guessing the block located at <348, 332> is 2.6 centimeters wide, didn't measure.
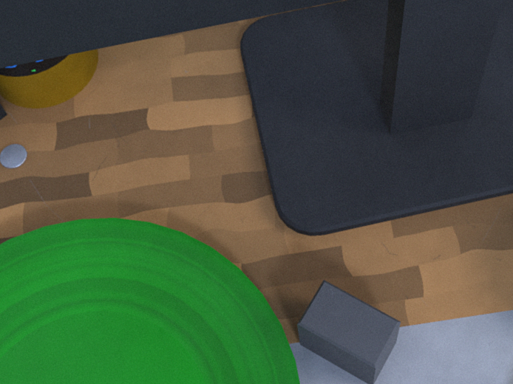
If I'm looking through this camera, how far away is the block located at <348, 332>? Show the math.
Actual span ≈ 5.0 cm
Endpoints: (306, 309), (388, 355)
Apparent span = √((388 - 306)² + (355 - 309)²) = 94 px
Focal length ≈ 840 px
Distance from the camera = focal length × actual span / apparent span = 840 × 5.0 / 94 = 44.7 cm
